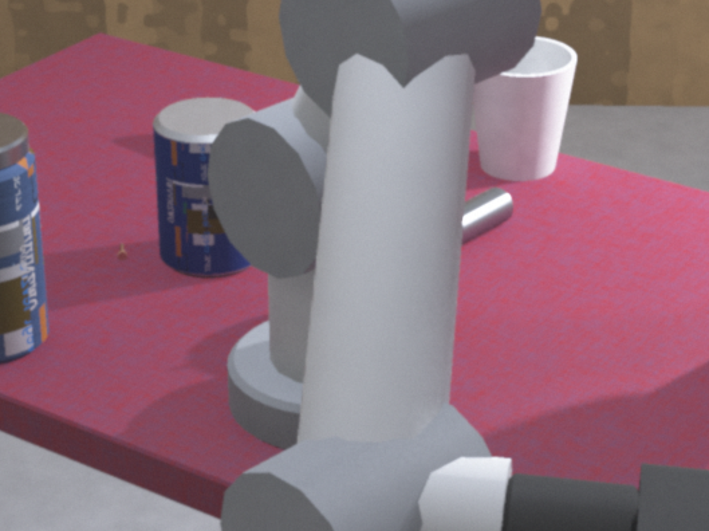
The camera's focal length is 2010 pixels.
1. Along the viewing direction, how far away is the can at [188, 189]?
about 138.1 cm
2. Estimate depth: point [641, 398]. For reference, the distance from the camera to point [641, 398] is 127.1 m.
It looks closer to 127.1 cm, so I'd double-check that 127.1 m.
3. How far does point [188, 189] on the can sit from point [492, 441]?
about 29.8 cm
